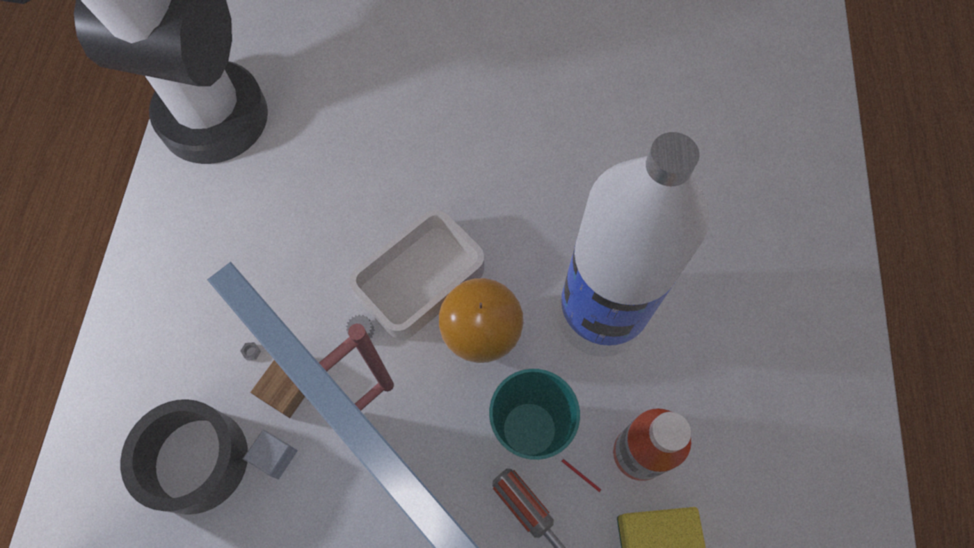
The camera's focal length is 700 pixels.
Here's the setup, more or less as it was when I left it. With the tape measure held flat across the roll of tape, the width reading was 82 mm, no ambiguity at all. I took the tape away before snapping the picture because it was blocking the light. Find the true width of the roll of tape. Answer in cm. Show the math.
Actual span ~ 8.2 cm (your figure)
Answer: 8.2 cm
